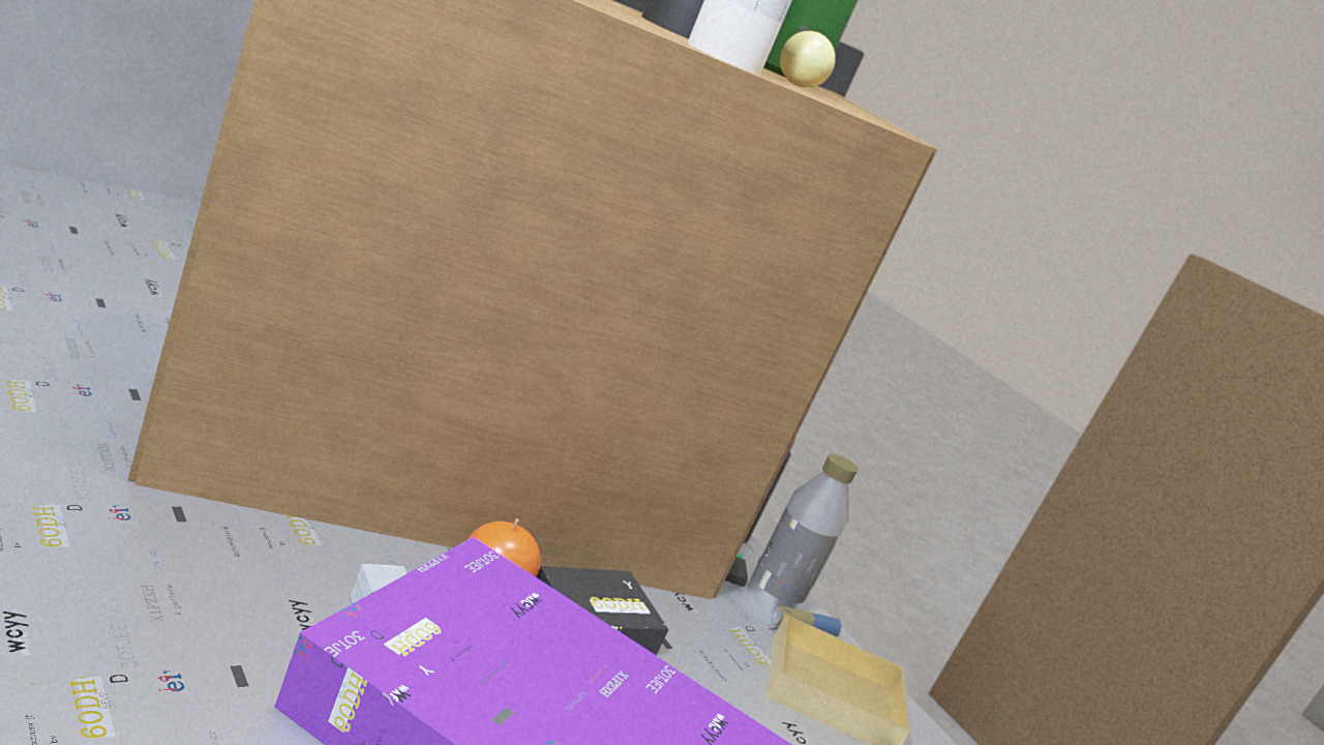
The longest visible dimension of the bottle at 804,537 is 161 millimeters.
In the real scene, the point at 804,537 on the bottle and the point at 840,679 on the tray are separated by 127 millimeters, point to point.
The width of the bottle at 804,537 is 53 millimeters.
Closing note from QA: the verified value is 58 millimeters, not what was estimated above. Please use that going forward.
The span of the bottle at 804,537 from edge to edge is 58 millimeters.
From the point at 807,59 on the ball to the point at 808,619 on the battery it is 538 millimeters.
